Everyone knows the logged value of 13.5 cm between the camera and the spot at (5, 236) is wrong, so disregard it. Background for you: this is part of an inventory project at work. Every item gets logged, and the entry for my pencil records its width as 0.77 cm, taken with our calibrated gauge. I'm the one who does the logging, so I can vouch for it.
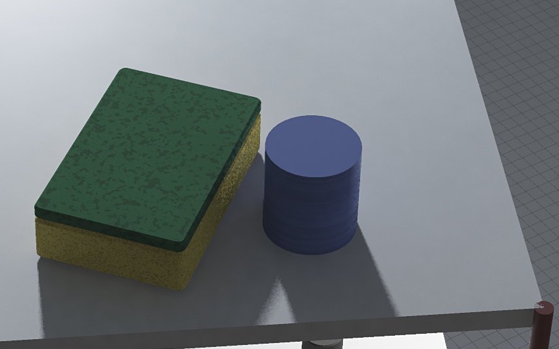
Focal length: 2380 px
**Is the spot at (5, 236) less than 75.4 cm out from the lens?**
No

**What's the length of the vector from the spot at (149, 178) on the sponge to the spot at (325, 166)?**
Estimated: 7.7 cm.

